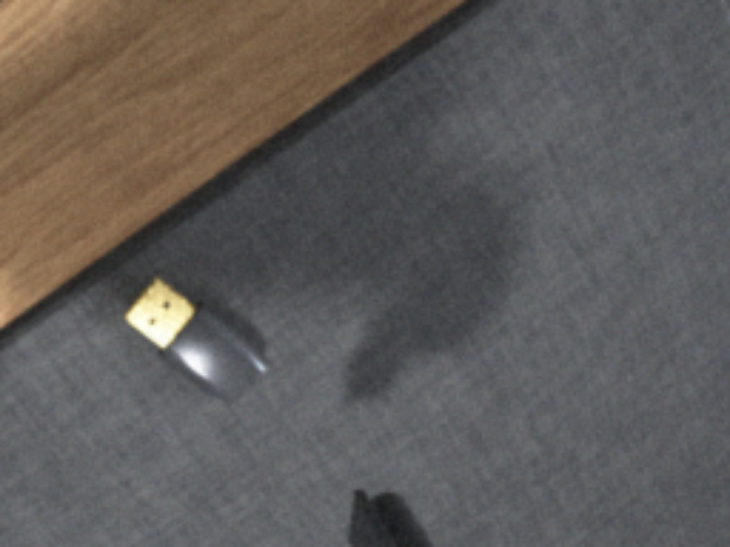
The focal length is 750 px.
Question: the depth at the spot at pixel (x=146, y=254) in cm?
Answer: 17.5 centimetres, roughly.

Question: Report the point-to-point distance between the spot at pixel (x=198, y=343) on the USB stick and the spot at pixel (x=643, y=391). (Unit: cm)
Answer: Around 14.1 centimetres.

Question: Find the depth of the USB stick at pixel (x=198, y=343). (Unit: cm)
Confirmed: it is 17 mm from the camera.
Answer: 17 mm can't be right. It looks like about 17.4 centimetres.

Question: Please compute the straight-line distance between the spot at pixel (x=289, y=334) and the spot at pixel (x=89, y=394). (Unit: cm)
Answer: Roughly 5.3 centimetres in a straight line.

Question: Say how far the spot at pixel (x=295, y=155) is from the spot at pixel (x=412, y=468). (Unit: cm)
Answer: ~9.3 centimetres

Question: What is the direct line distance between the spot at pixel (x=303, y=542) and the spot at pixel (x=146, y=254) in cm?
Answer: My estimate is 9.4 centimetres.

